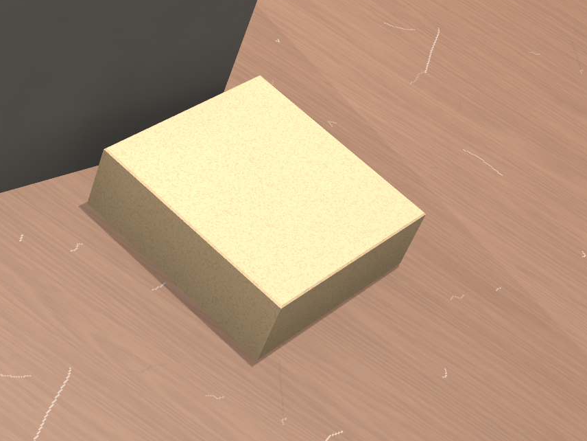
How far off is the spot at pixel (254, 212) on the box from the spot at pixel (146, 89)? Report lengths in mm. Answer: 78 mm.
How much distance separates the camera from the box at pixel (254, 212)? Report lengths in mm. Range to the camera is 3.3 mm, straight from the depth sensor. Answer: It looks closer to 641 mm, so I'd double-check that 3.3 mm.
